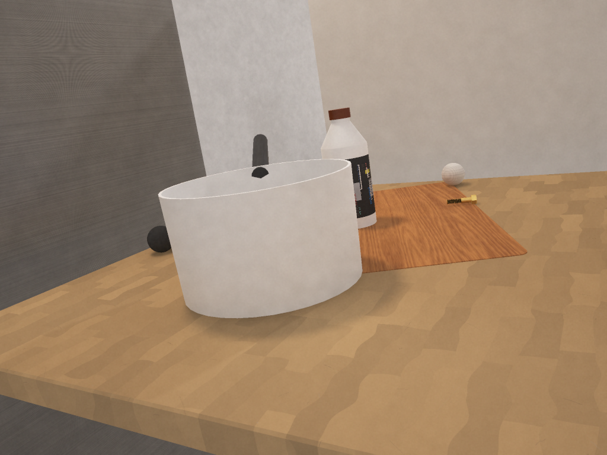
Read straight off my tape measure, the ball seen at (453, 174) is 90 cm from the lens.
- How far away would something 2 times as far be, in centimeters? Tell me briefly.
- It works out to 180 cm.
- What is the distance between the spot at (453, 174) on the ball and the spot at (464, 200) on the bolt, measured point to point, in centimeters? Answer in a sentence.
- The direct distance between the spot at (453, 174) on the ball and the spot at (464, 200) on the bolt works out to 14.4 cm.
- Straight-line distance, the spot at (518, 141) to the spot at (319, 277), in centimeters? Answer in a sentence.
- The Euclidean distance from the spot at (518, 141) to the spot at (319, 277) measures 82.1 cm.
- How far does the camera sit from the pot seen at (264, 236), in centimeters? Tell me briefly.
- The pot seen at (264, 236) sits 45.5 cm from the camera.
